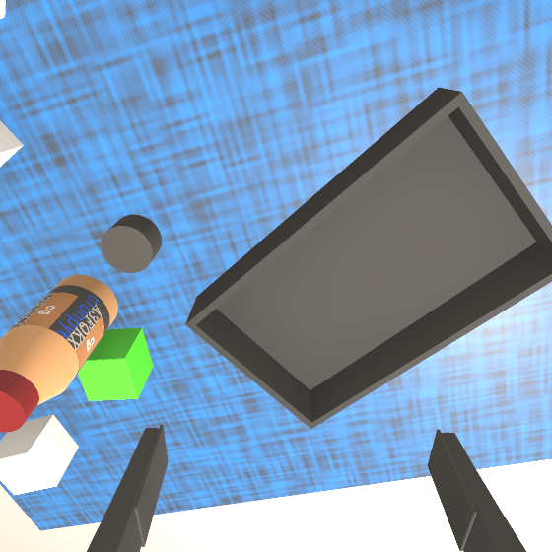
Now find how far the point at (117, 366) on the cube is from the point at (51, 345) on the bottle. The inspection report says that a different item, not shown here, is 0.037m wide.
I get 0.057m.
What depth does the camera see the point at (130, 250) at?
Looks like 0.252m.
